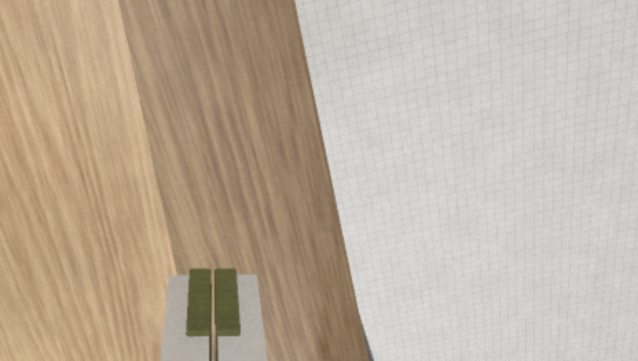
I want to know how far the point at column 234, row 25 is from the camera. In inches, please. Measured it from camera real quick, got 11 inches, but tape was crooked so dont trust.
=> 9.3
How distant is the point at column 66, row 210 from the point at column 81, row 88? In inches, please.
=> 3
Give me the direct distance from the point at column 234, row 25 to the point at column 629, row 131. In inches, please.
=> 54.9
